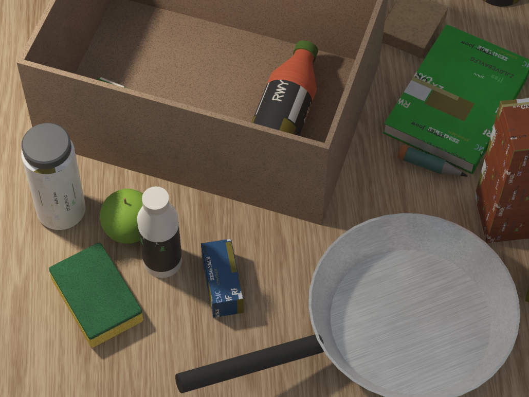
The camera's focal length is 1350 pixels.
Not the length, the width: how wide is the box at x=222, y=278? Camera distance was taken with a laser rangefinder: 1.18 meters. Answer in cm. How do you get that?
Distance ≈ 118.0 cm (your figure)
Edge pixels: (206, 281), (238, 275)
Size in the image = √((238 - 206)² + (281 - 275)²) = 33 px
True size = distance · size in the image / focal length = 118.0 · 33 / 1350 = 2.9 cm
